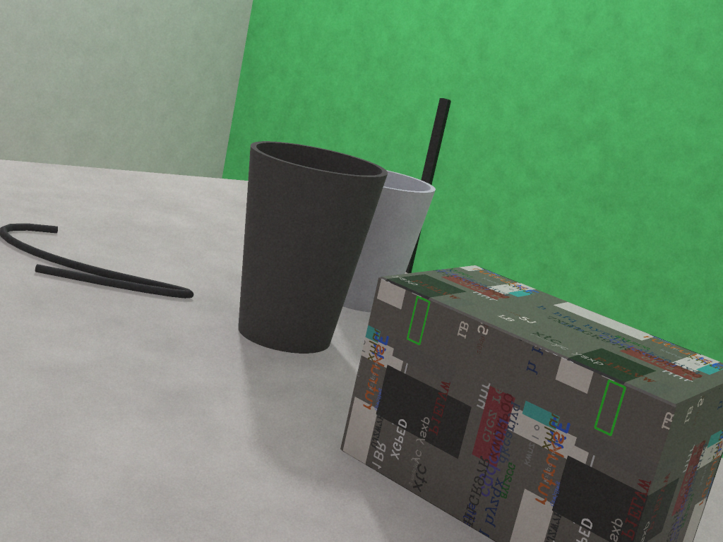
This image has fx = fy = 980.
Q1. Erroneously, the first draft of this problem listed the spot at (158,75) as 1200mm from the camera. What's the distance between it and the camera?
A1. 3700mm

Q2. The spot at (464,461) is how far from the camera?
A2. 378mm

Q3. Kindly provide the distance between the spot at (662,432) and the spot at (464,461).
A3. 83mm

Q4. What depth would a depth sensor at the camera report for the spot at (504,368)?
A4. 364mm

